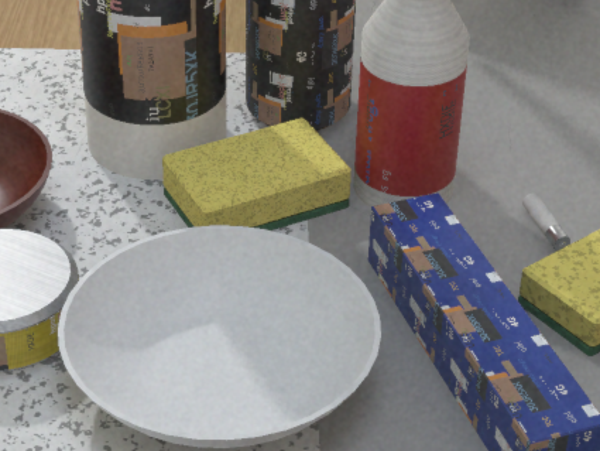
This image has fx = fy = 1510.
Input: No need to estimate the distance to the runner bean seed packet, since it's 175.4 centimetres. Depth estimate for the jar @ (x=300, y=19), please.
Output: 90.9 centimetres.
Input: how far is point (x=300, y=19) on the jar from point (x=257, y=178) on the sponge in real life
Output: 10.5 centimetres.
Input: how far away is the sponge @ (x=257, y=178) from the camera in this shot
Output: 87.6 centimetres.
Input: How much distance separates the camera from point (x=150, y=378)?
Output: 77.7 centimetres.
